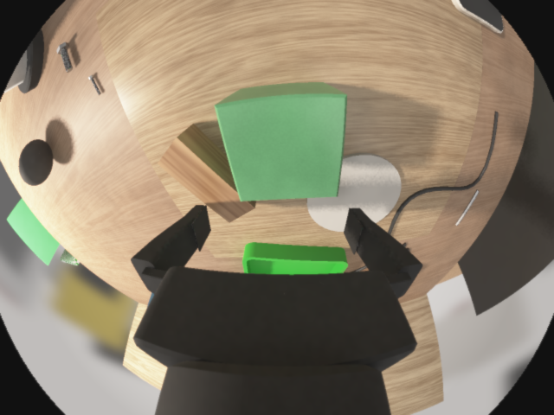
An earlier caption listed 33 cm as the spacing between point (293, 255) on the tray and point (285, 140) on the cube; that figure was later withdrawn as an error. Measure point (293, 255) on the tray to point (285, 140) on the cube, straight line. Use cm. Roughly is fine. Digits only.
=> 16
